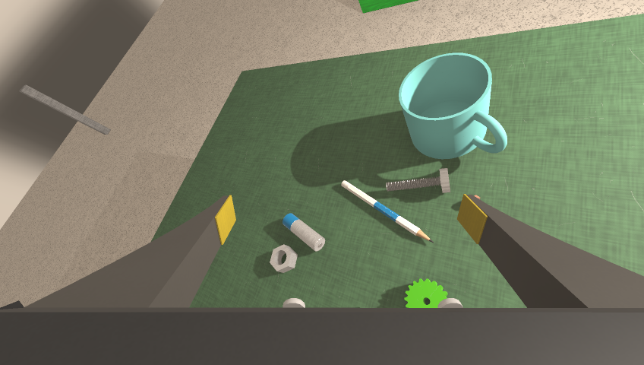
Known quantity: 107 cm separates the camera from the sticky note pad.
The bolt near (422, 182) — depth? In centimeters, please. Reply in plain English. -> I'd estimate 31 cm.
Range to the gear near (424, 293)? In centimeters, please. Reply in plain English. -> 27 cm, roughly.
